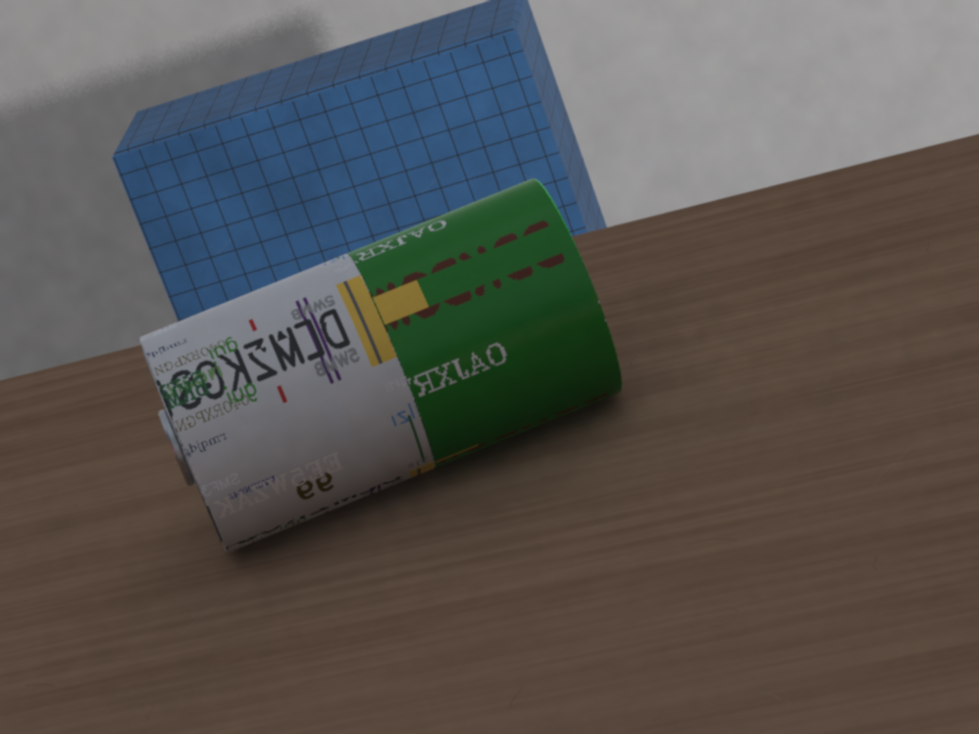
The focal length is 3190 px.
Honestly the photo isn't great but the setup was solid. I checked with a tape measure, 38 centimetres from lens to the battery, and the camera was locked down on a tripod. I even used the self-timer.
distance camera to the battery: 38 centimetres
